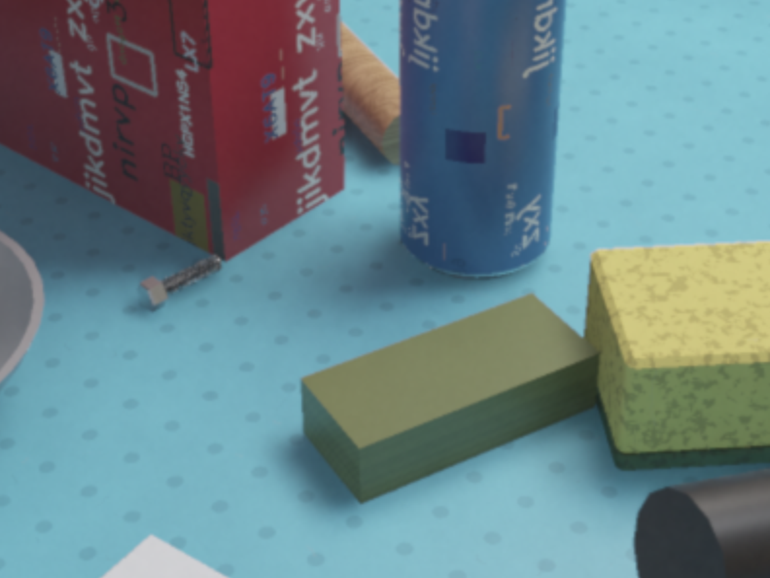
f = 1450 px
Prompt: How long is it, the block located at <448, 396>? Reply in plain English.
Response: 86 mm or so.

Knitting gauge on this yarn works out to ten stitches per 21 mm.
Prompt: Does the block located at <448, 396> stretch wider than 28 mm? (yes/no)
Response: yes

